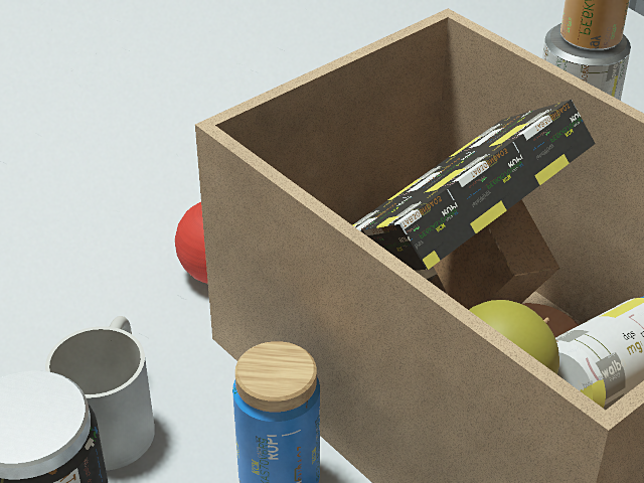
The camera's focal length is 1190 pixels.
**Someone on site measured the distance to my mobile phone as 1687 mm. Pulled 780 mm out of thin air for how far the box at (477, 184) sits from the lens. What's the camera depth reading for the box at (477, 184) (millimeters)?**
821 mm

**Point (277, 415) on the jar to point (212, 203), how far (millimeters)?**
179 mm

